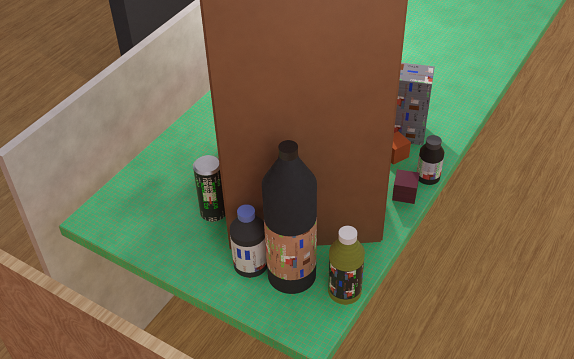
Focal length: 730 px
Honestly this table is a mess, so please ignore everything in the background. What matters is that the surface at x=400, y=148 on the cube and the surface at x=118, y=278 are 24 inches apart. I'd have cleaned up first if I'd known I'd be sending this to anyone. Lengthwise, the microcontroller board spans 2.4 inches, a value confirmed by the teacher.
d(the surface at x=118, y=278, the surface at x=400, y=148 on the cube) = 24 inches
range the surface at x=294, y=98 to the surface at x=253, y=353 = 31.4 inches
